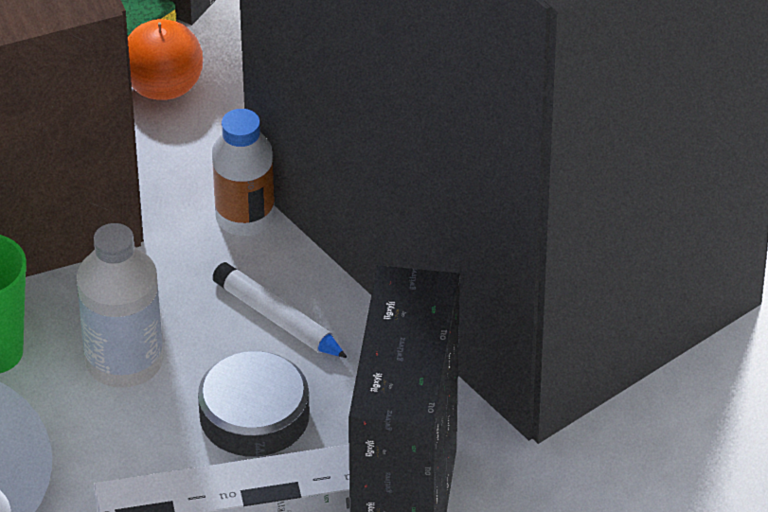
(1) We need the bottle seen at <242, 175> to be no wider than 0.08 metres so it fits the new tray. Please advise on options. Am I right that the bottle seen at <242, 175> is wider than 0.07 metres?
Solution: No
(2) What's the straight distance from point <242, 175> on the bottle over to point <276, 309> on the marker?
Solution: Around 0.11 metres
